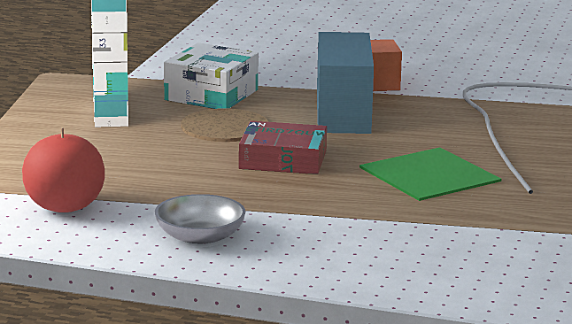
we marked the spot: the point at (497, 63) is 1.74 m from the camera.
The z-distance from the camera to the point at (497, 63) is 1.74 m.
